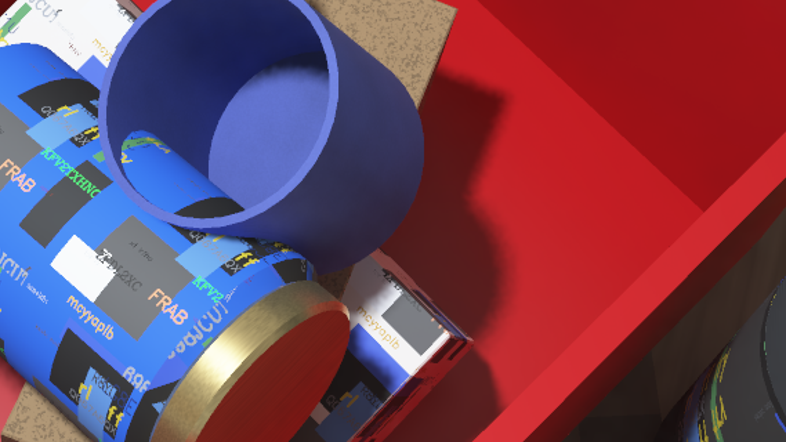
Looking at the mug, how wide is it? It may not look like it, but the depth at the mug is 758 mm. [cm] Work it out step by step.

Depth = 75.8 cm (from the question)
Edges: (152, 5), (363, 257)
Size in the image = √((363 − 152)² + (257 − 5)²) = 329 px
Focal length ≈ 1980 px
Actual size = depth × size in the image / focal length = 75.8 × 329 / 1980 = 12.6 cm
